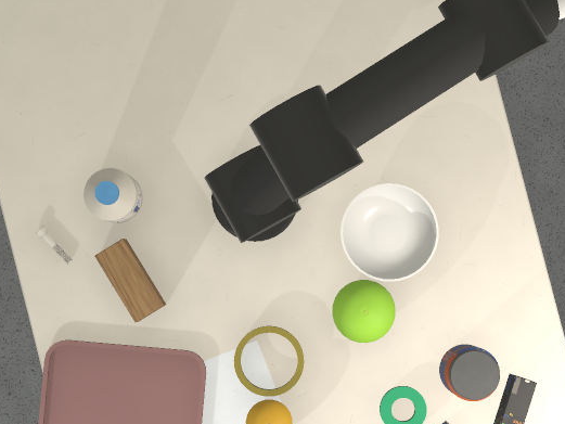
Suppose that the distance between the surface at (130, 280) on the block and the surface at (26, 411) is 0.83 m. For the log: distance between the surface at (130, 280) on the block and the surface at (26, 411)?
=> 0.83 m
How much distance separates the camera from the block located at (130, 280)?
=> 2.42 m
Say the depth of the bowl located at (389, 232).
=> 2.47 m
